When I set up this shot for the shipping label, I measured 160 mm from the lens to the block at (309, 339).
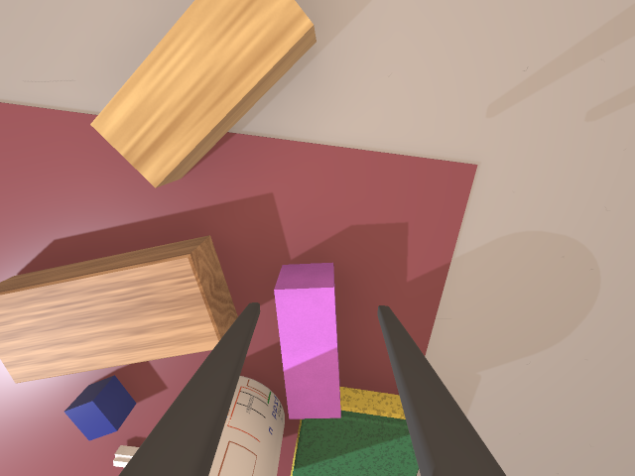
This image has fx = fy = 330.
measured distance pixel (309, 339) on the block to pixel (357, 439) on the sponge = 73 mm
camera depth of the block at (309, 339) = 160 mm
